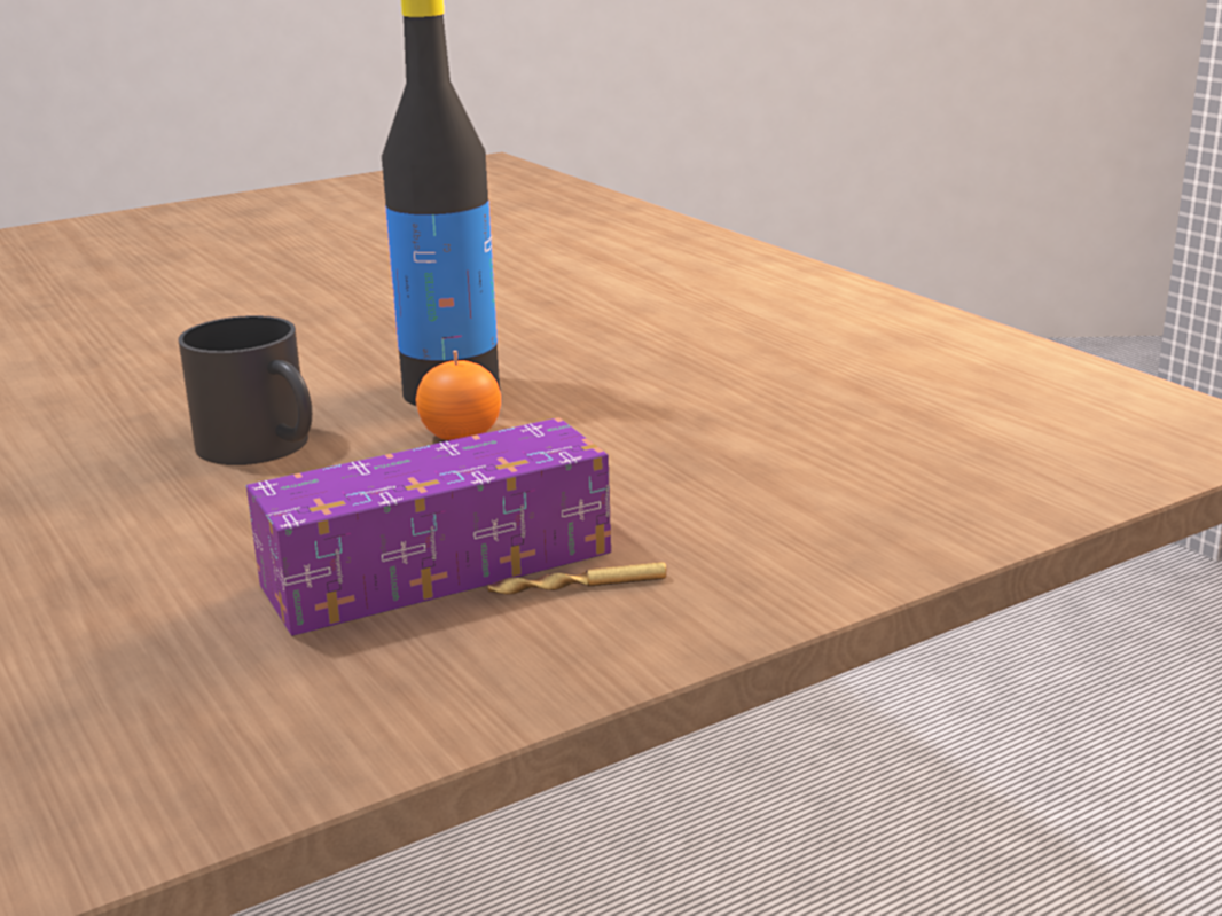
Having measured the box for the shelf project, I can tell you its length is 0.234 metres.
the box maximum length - 0.234 metres
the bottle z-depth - 1.184 metres
